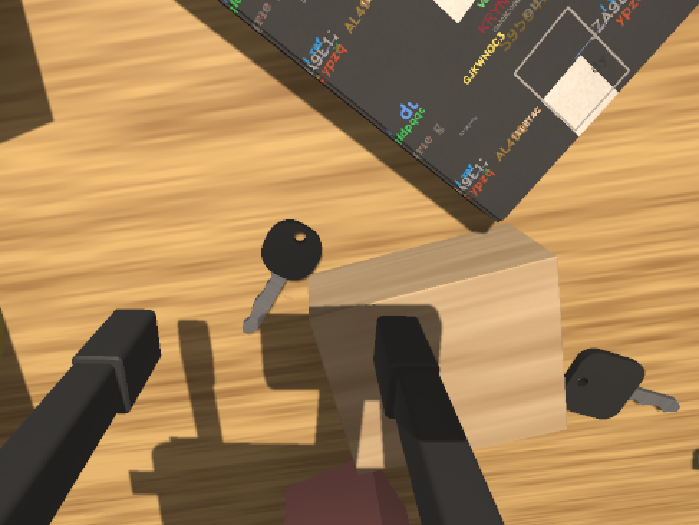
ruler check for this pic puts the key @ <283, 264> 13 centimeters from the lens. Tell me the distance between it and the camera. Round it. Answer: 13 centimeters
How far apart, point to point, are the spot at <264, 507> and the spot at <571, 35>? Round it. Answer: about 17 centimeters
